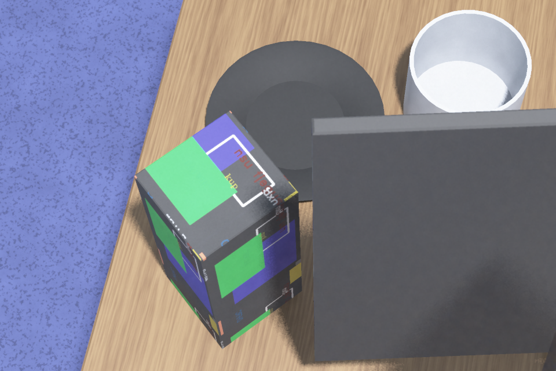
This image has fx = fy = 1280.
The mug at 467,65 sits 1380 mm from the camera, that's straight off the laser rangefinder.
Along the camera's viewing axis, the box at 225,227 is 1045 mm out.
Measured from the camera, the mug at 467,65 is 1380 mm away.
